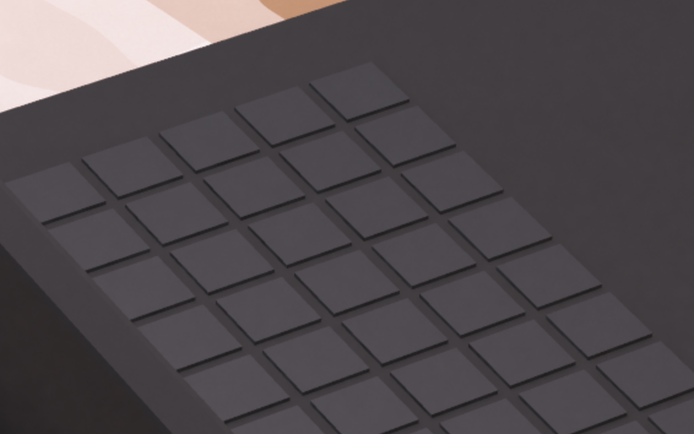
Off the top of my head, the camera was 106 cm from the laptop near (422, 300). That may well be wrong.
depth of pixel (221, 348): 109 cm
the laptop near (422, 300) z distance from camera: 111 cm
